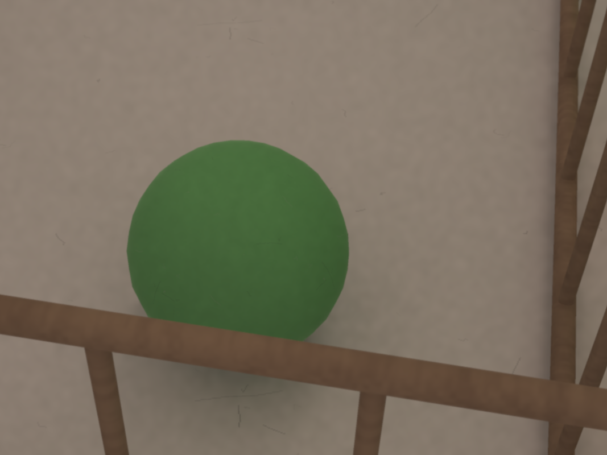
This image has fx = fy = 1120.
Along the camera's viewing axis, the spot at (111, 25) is 39.6 centimeters out.
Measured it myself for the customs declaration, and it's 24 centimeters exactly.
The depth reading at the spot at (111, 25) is 24 centimeters.
